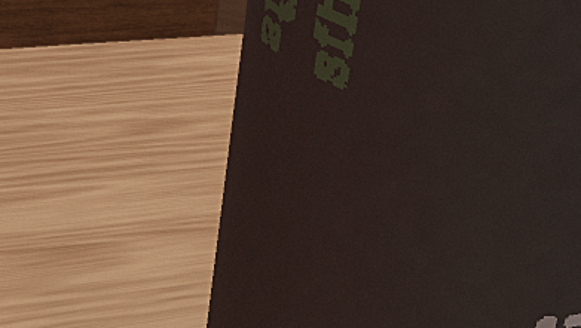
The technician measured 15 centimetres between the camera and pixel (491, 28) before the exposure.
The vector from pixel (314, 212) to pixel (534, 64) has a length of 3 centimetres.
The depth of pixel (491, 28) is 15 centimetres.
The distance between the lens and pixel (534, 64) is 15 centimetres.
